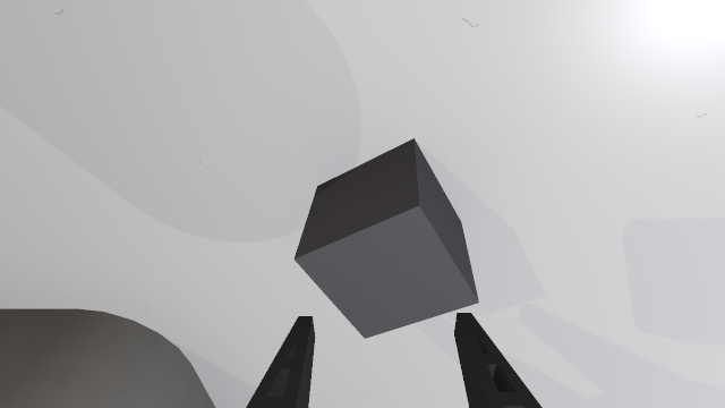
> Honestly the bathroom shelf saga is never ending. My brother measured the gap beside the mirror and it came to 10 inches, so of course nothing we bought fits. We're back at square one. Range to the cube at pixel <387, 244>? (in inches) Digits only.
3.6
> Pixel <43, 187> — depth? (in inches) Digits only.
5.3
